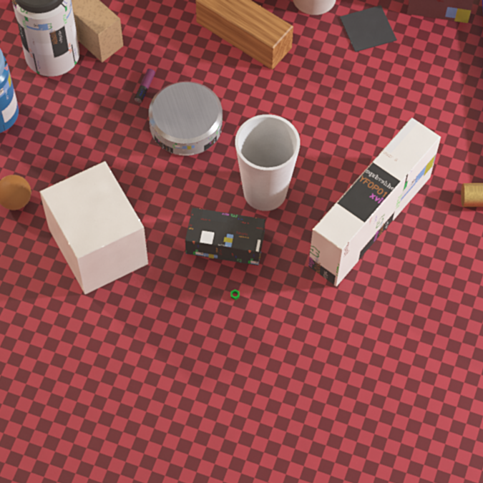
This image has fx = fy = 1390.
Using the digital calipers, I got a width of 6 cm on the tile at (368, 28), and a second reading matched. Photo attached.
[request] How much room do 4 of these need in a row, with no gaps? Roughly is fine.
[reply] 24 cm
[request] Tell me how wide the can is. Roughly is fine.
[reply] 9 cm
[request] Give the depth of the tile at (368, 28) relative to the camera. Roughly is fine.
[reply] 190 cm
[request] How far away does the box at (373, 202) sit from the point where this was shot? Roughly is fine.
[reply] 167 cm
